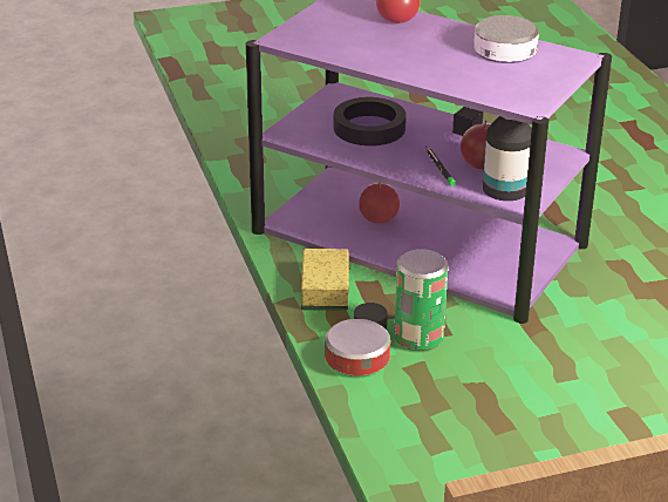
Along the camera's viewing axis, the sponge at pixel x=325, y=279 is 6 feet out.
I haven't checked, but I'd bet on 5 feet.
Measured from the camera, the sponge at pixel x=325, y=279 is 6 feet away.
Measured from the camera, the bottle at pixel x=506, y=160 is 6 feet away.
